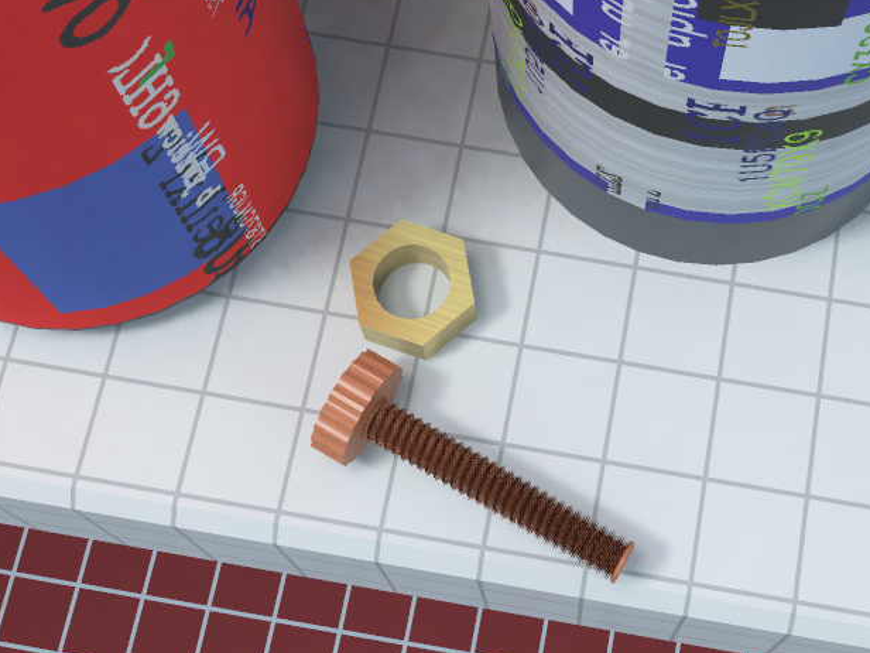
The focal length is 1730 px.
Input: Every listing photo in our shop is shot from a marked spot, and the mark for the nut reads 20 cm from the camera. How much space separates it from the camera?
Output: 20 cm
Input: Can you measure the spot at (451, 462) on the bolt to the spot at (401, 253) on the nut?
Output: 2.6 cm
